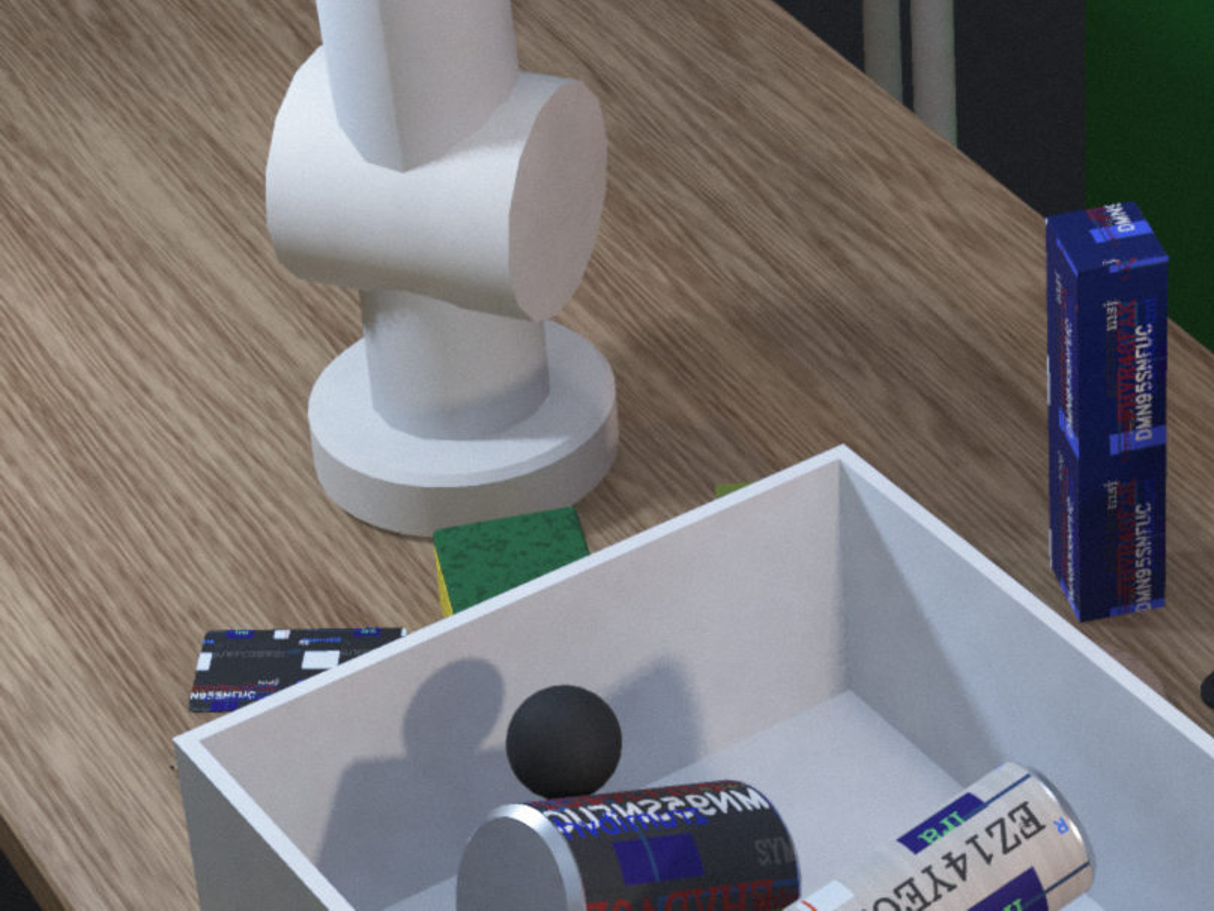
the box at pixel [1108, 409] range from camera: 171 centimeters
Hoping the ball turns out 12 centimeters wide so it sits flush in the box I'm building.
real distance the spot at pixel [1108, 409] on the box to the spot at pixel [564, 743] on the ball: 30 centimeters
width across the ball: 4 centimeters
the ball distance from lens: 153 centimeters
